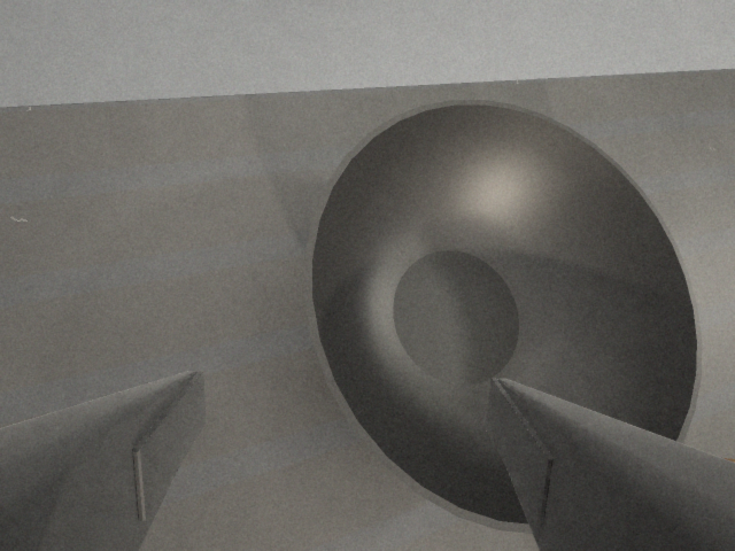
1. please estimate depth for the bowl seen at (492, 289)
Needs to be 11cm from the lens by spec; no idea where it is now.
The scene depth at the bowl seen at (492, 289) is 25.6cm.
